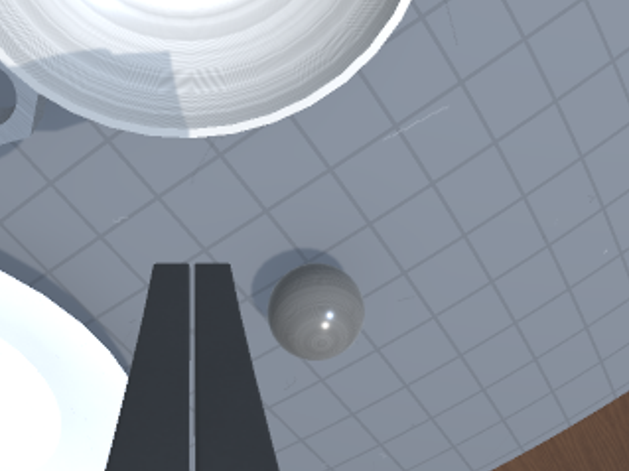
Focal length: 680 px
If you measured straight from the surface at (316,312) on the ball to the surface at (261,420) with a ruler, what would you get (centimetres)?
18 cm
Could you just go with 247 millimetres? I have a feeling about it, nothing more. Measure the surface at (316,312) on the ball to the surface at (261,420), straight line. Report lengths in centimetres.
18 cm
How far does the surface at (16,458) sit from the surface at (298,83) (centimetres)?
25.6 cm
